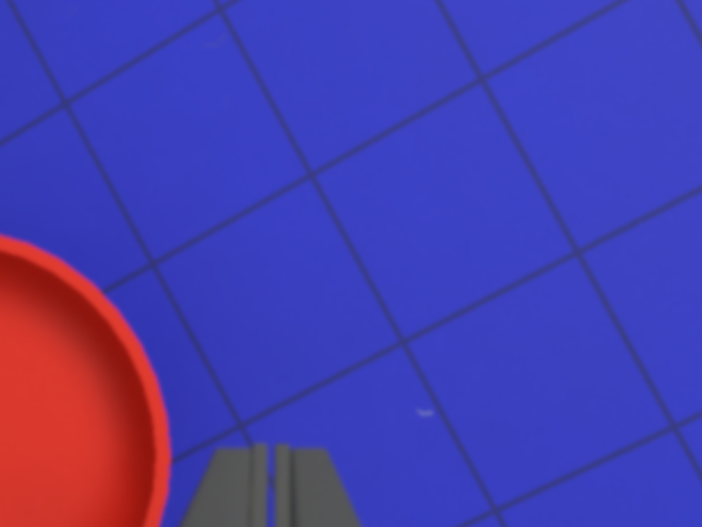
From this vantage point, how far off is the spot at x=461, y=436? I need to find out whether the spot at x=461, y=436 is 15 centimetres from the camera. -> ~22 centimetres
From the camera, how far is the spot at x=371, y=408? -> ~23 centimetres
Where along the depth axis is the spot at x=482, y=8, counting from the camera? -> ~21 centimetres
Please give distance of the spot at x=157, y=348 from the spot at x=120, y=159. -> ~4 centimetres
